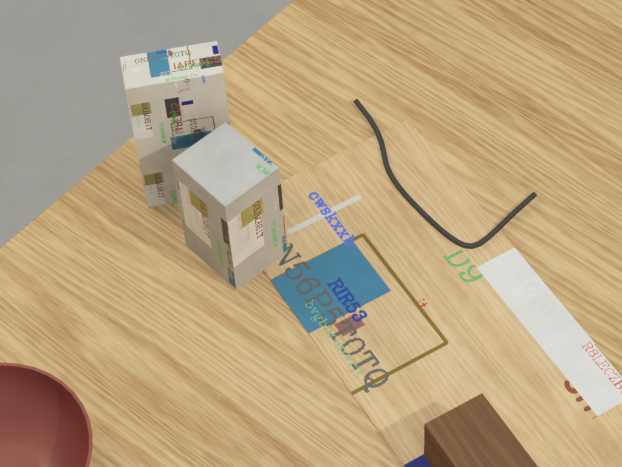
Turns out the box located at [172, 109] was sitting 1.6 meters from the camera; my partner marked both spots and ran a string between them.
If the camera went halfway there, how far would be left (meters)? 0.8 meters
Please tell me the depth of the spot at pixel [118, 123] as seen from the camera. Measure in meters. 3 meters
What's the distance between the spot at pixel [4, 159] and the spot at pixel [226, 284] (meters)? 1.4 meters
